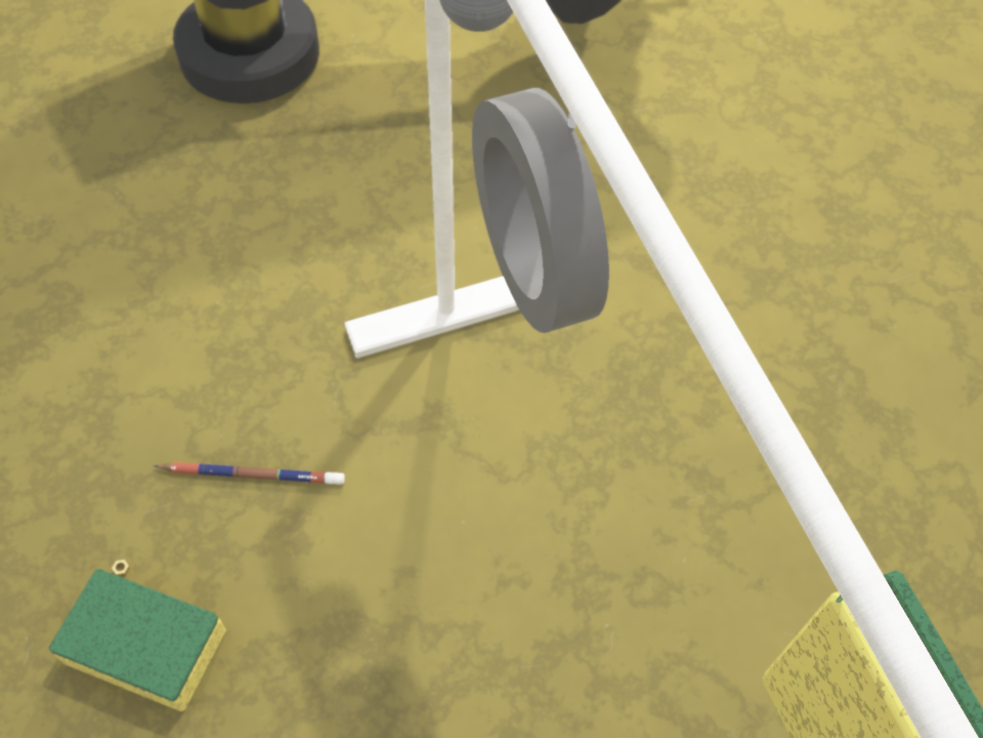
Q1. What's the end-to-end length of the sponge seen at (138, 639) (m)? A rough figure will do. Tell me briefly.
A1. I'd put the sponge seen at (138, 639) at 0.1 m.

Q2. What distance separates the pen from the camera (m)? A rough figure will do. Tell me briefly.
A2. Its depth is about 0.78 m.

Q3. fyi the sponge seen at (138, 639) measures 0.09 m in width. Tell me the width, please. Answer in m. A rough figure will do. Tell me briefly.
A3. 0.09 m

